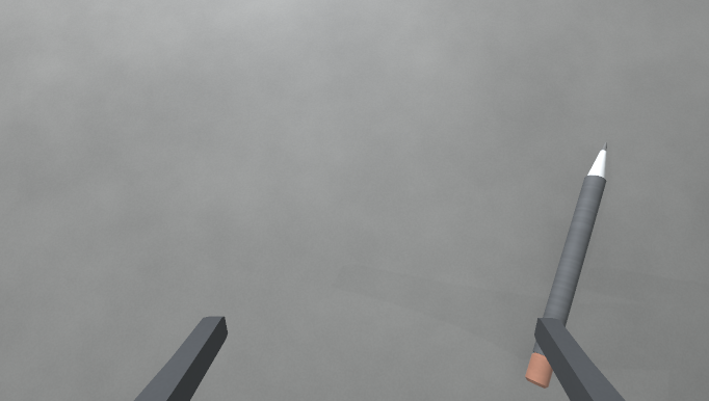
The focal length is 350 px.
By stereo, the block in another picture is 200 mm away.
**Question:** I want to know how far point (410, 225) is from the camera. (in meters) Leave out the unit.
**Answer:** 0.15

